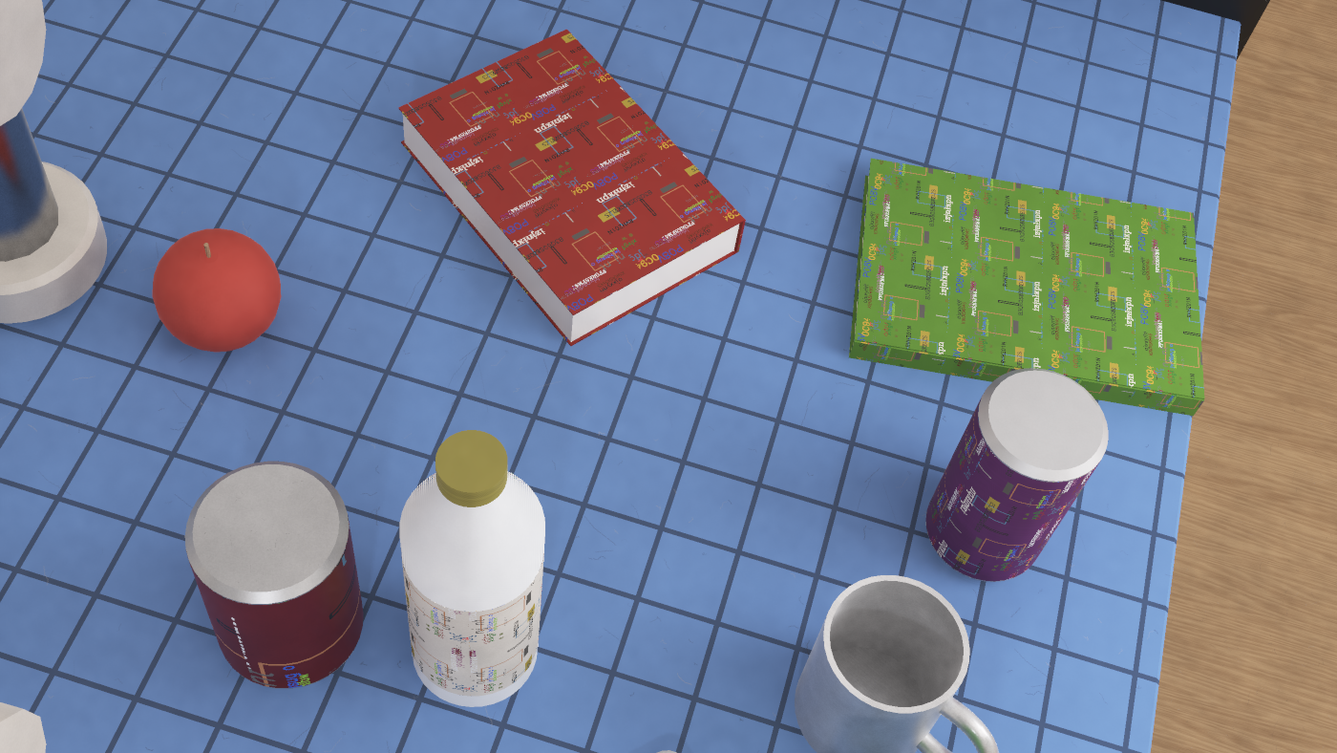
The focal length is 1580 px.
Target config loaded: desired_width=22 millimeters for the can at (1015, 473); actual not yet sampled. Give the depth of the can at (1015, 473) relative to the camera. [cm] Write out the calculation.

Physical span ≈ 6.4 cm
Edge pixels: (956, 446), (1072, 504)
Apparent span = √((1072 - 956)² + (504 - 446)²) = 130 px
Depth = focal length × physical span / apparent span = 1580 × 6.4 / 130 = 77.8 cm
